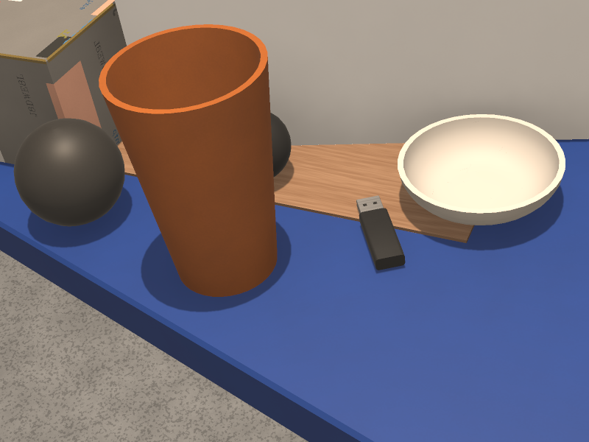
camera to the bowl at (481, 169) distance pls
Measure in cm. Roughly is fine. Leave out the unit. 47
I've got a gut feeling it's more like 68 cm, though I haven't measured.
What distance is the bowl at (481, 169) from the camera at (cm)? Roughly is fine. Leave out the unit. 47
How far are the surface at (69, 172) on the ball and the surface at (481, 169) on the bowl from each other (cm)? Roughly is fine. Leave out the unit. 21
